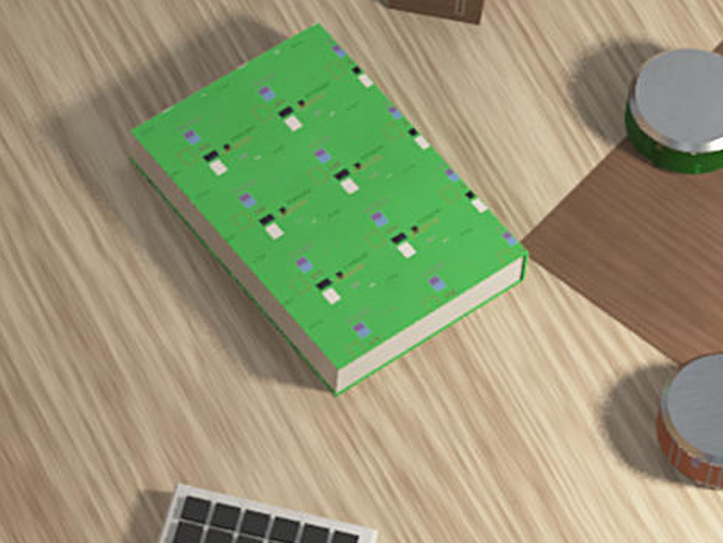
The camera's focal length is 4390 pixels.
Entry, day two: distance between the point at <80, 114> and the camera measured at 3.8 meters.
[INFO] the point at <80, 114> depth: 3.8 meters
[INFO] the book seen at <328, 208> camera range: 3.7 meters
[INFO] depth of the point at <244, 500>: 3.6 meters
